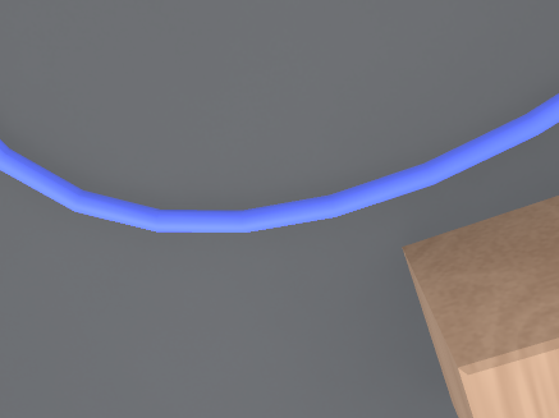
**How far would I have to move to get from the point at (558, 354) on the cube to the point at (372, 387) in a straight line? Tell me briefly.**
About 5.8 cm, straight-line.

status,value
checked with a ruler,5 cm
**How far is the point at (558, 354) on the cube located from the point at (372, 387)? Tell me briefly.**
It comes to 5 cm.

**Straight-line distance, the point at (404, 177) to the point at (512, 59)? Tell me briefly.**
It comes to 2.4 cm.

